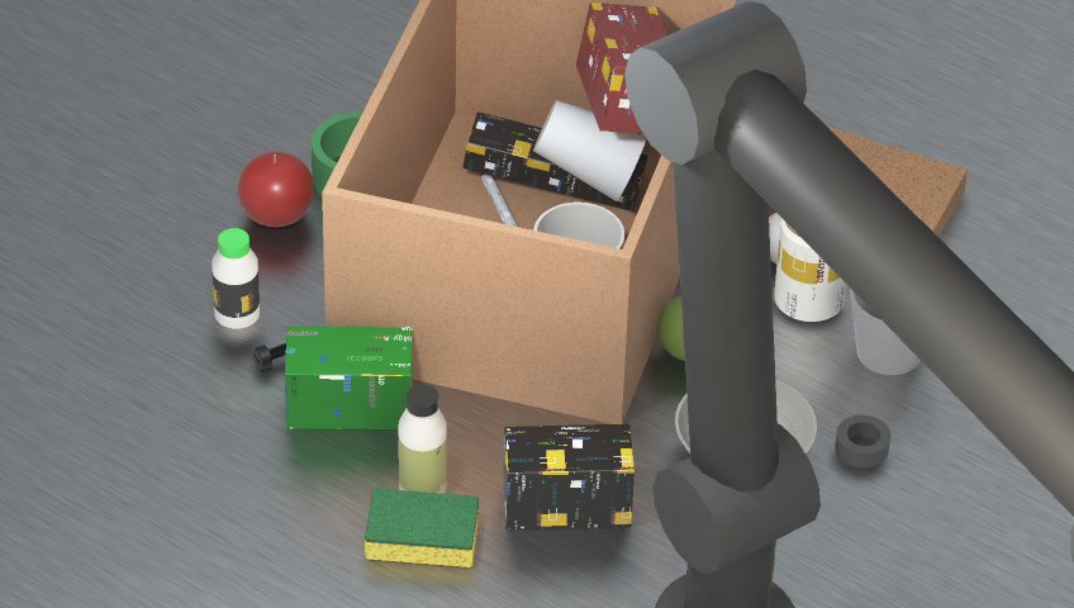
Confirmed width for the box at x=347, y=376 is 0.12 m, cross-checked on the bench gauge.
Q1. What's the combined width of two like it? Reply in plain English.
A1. Going by the figure you gave, it's 0.24 m.

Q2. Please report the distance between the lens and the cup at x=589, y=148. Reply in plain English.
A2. The depth is 3.65 m.

